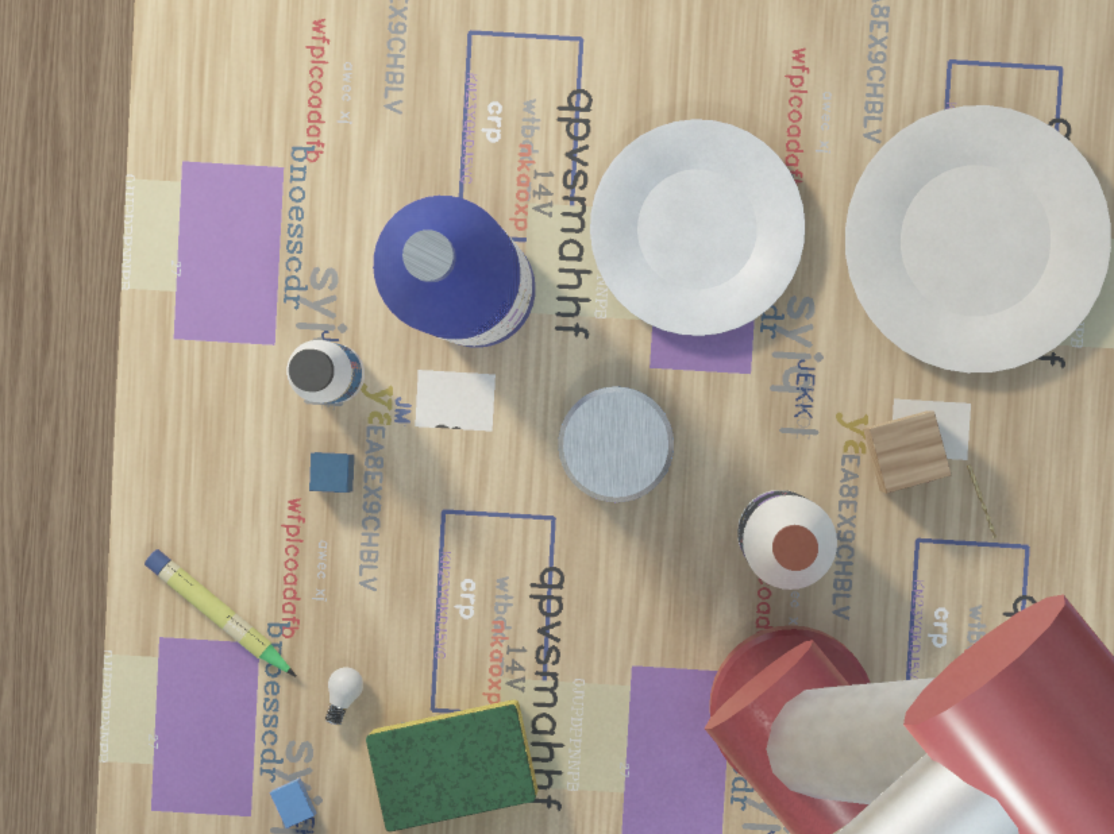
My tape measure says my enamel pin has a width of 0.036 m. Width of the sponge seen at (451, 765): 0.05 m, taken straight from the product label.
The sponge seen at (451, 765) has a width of 0.05 m.
